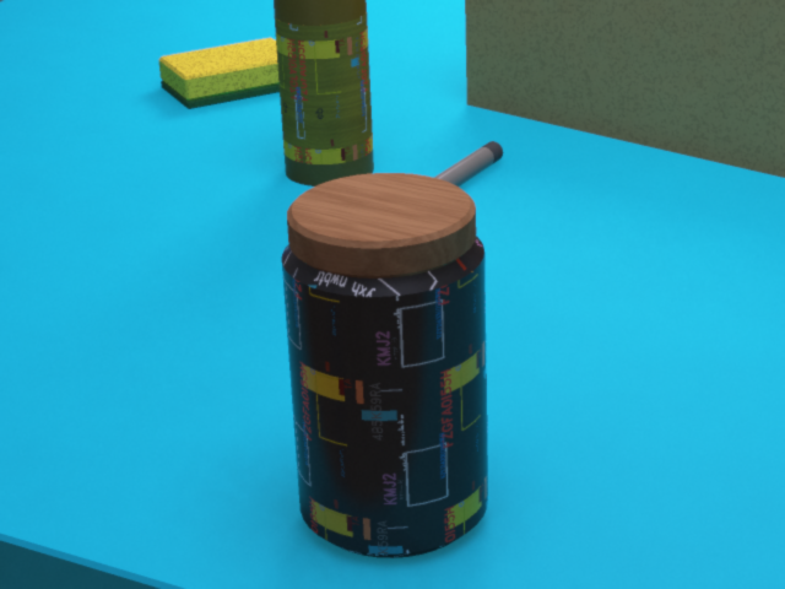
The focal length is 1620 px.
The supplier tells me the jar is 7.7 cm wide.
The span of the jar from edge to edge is 7.7 cm.
